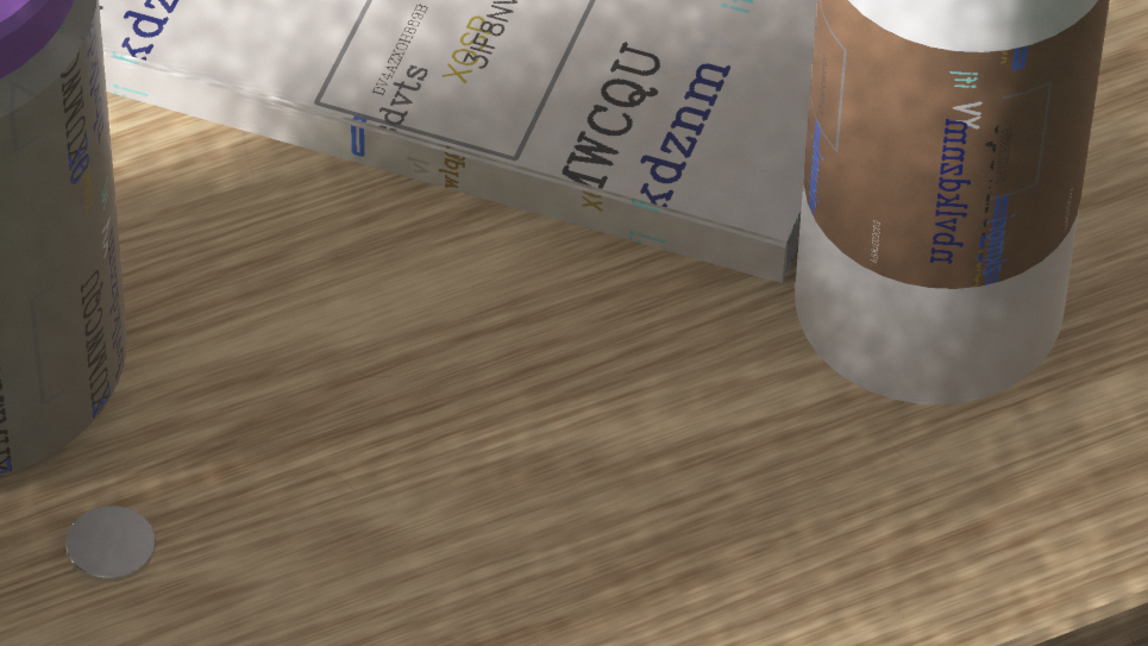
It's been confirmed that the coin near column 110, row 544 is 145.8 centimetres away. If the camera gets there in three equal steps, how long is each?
48.6 centimetres
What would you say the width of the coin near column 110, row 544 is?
2.5 centimetres
